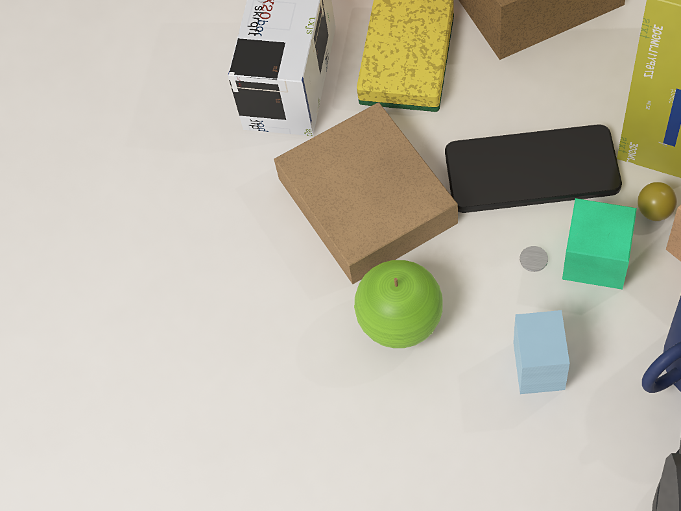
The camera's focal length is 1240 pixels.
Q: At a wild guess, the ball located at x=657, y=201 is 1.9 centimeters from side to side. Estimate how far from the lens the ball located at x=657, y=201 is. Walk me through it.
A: Real span ~ 3.1 cm
Opposite edges: (643, 215), (671, 187)
Span in the image = sqrt((671 - 643)**2 + (215 - 187)**2) = 40 px
Distance = focal length * real span / span in the image = 1240 * 3.1 / 40 = 96.1 cm
